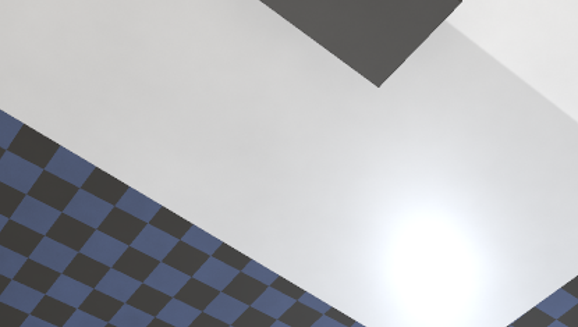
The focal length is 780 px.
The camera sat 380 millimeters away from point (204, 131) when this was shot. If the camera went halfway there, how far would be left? 190 millimeters
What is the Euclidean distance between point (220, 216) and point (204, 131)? 53 millimeters
